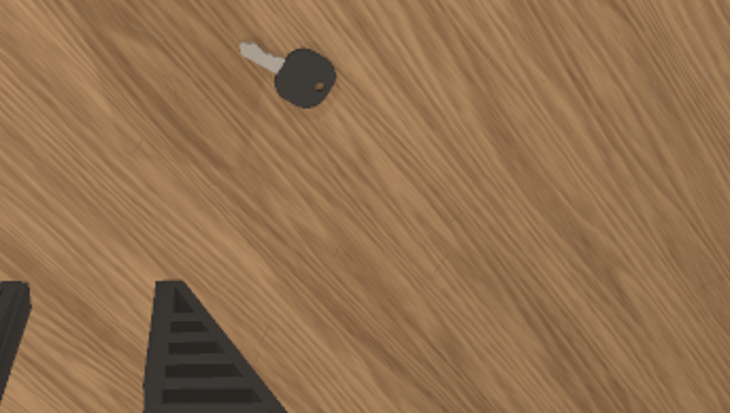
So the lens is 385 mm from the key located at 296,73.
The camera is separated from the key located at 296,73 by 385 mm.
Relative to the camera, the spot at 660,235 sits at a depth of 481 mm.
